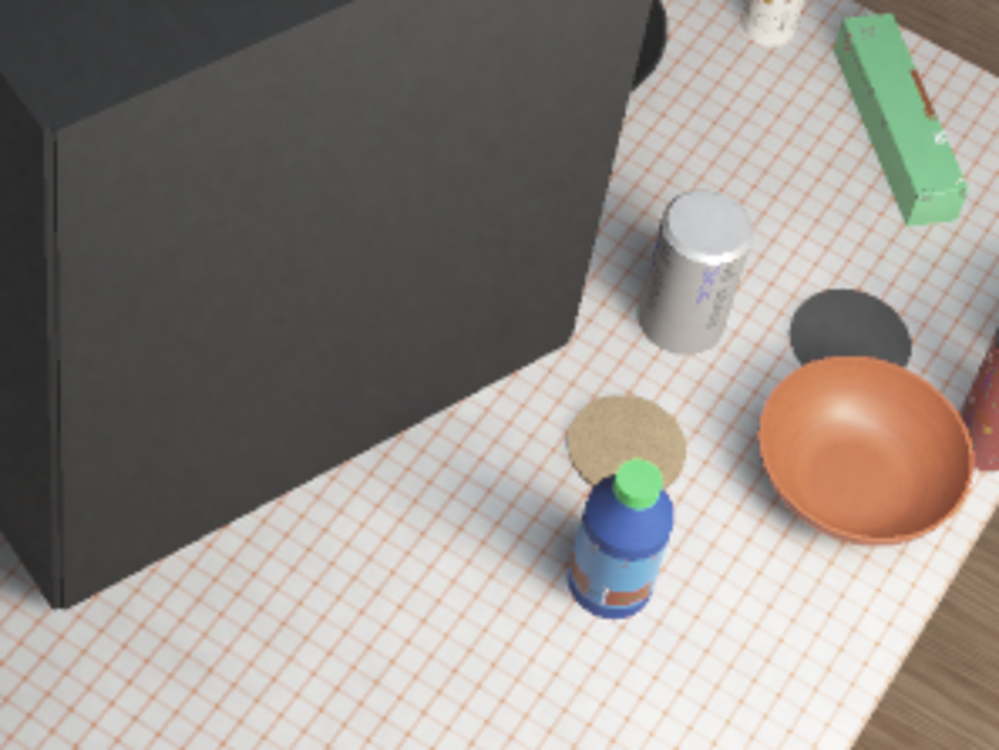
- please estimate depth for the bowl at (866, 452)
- 1.94m
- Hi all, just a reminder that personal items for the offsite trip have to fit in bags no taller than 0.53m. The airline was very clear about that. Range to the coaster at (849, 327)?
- 2.01m
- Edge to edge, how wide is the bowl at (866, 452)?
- 0.15m
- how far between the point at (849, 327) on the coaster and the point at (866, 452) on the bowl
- 0.11m
